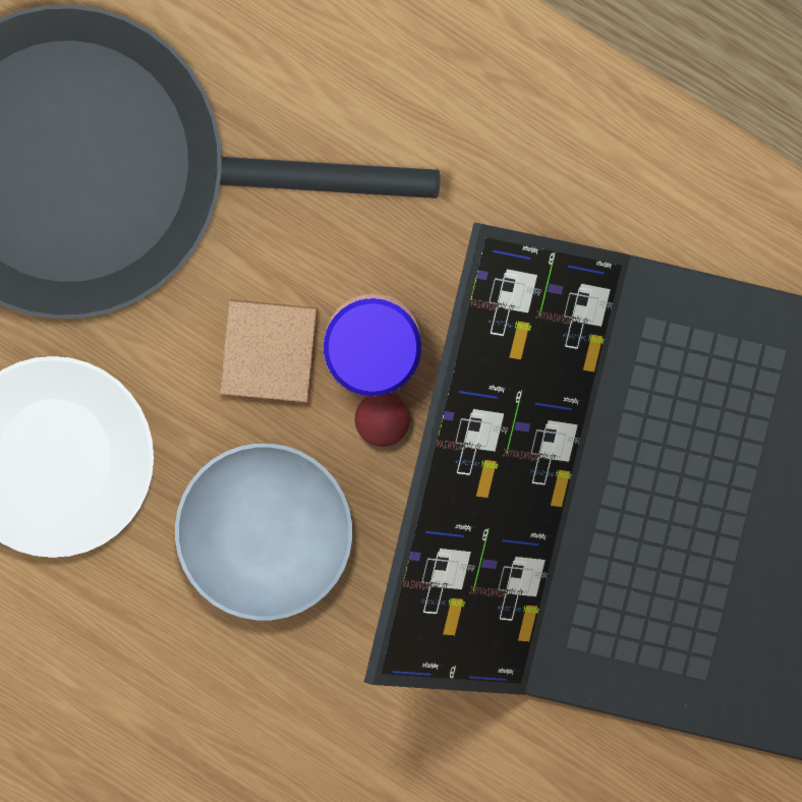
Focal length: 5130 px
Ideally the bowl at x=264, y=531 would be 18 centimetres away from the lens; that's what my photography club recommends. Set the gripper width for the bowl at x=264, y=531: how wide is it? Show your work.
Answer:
Depth ≈ 395.0 cm
Edges: (175, 531), (351, 531)
Apparent span = 351 - 175 = 176 px
Real span = depth · apparent span / focal length = 395.0 · 176 / 5130 = 13.6 cm
